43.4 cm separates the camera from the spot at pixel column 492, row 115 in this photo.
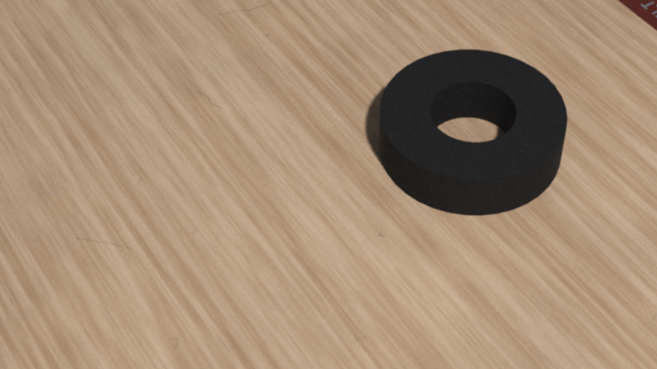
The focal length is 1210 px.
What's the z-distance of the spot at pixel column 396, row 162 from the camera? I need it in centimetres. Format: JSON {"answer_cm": 40.9}
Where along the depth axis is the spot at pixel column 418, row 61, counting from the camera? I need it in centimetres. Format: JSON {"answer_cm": 43.3}
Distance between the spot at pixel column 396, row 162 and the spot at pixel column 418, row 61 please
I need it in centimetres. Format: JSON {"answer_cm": 4.5}
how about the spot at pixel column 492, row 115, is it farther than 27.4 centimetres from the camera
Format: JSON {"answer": true}
